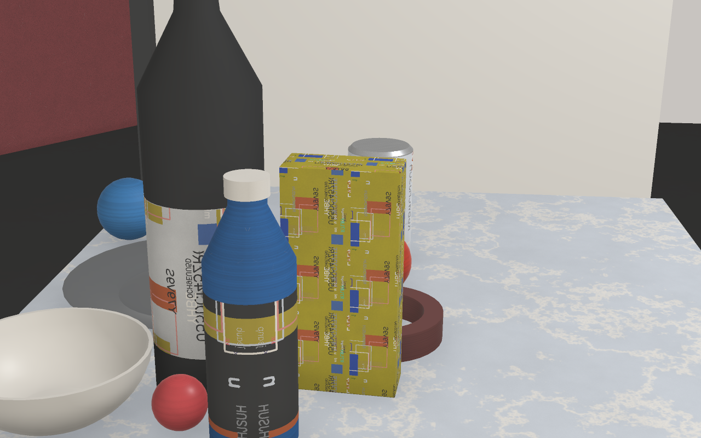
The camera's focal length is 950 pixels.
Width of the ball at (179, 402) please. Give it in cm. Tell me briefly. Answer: It's about 3.8 cm across.
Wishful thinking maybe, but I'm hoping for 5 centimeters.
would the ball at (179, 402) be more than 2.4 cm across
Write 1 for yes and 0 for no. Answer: 1
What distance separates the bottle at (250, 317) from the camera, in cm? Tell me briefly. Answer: Around 61.1 cm.
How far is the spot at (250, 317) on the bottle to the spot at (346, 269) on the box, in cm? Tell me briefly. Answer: That's roughly 10.9 cm.
